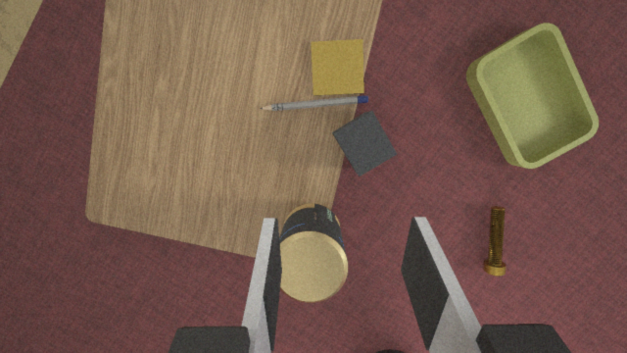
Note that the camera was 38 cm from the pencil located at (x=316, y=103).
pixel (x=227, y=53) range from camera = 38 cm
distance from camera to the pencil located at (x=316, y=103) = 38 cm
